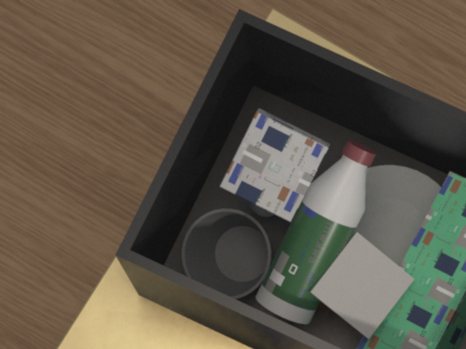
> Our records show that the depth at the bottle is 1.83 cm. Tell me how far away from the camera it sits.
It looks closer to 1.83 m, so I'd double-check that 1.83 cm.
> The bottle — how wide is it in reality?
0.06 m
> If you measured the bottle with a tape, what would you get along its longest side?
0.18 m
